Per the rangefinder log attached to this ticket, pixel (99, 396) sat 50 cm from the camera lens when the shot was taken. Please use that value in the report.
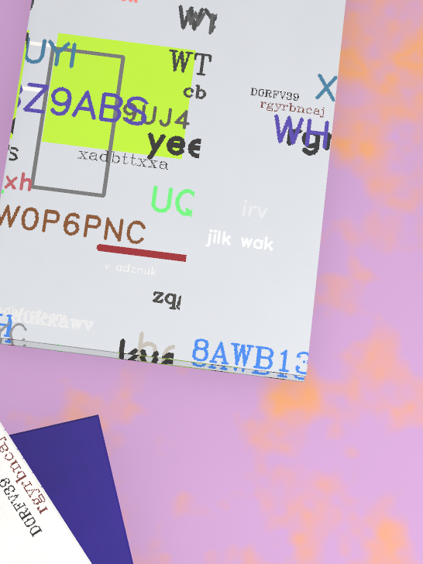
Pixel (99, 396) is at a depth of 50 cm.
